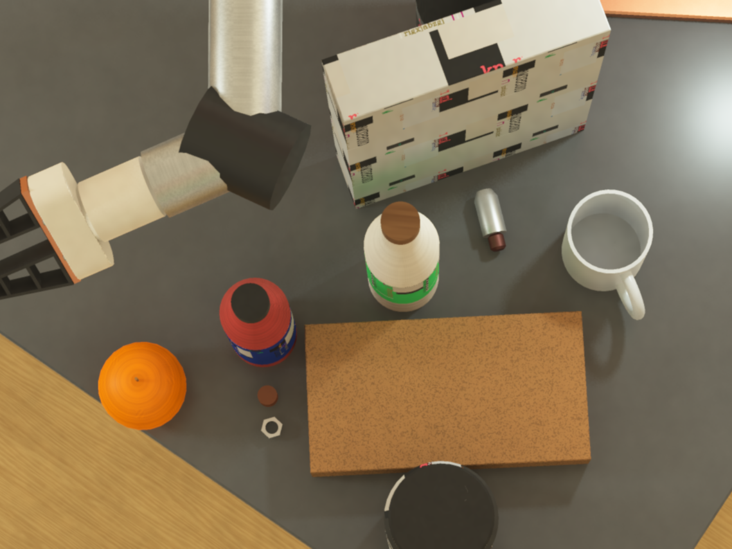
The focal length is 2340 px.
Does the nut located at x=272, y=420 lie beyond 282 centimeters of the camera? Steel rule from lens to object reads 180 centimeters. no
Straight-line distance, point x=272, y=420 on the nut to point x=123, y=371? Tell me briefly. 12 centimeters
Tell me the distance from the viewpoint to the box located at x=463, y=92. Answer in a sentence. The camera is 160 centimeters from the box located at x=463, y=92.
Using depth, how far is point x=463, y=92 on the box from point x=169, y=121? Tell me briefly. Straight line: 34 centimeters.
